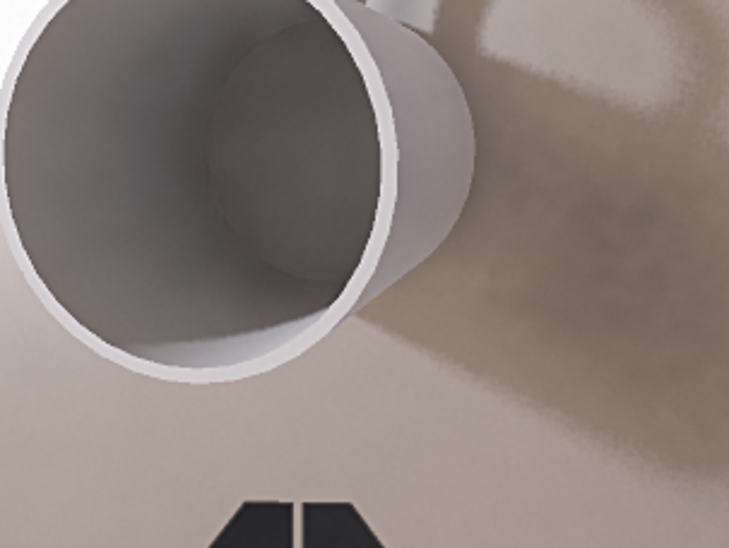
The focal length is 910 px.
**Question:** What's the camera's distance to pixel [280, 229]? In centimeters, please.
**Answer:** roughly 28.3 centimeters

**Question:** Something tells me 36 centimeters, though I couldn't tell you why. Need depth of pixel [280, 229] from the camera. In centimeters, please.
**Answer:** roughly 28.3 centimeters

